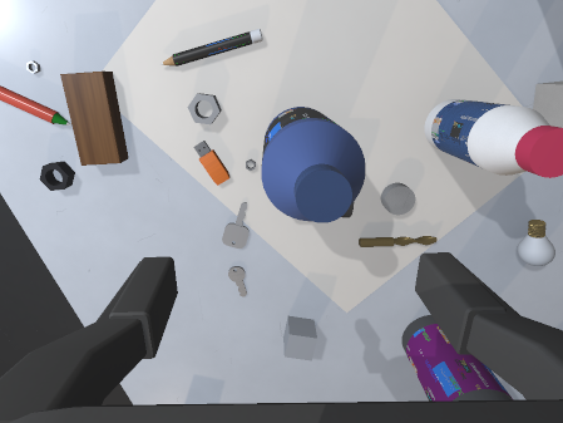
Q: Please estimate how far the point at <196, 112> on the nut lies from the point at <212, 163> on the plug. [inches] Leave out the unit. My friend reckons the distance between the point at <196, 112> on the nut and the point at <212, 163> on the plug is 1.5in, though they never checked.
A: 2
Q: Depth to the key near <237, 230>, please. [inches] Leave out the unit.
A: 14.3
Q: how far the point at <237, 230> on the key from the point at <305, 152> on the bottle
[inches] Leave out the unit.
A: 7
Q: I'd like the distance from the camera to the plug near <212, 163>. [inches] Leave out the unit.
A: 13
